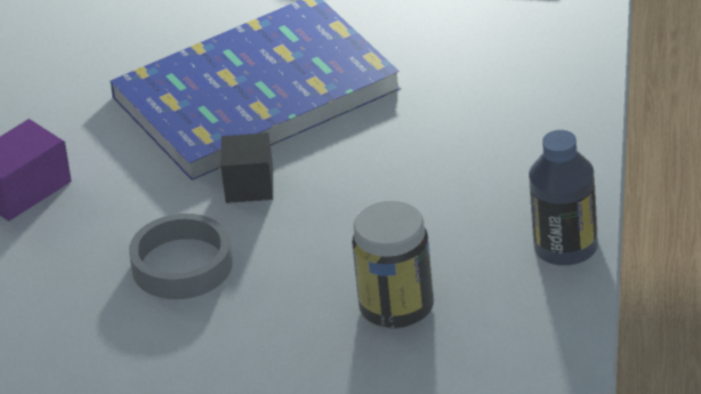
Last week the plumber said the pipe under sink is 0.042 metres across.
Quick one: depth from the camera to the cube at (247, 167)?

~3.55 metres

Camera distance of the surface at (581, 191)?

~3.42 metres

